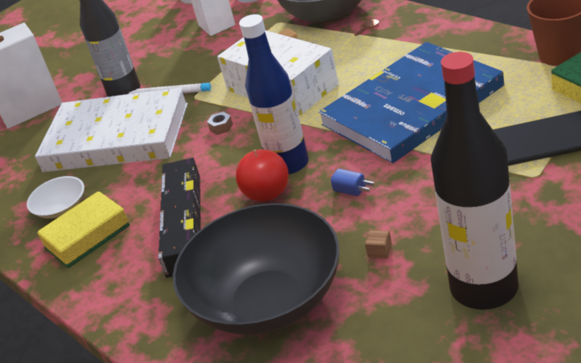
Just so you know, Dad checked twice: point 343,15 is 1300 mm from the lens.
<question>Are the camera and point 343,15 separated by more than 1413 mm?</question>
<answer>No.</answer>
